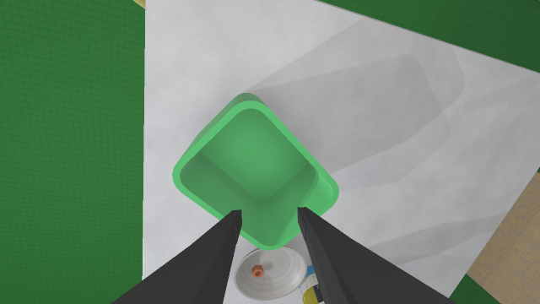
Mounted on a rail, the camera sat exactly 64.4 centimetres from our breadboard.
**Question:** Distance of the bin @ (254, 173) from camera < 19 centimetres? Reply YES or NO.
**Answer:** NO

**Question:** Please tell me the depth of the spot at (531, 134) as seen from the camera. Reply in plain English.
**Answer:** Roughly 30.7 centimetres from the viewpoint.

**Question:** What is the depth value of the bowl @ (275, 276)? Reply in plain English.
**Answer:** The camera is 32.8 centimetres from the bowl @ (275, 276).

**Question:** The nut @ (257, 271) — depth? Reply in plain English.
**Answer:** 31.9 centimetres, roughly.

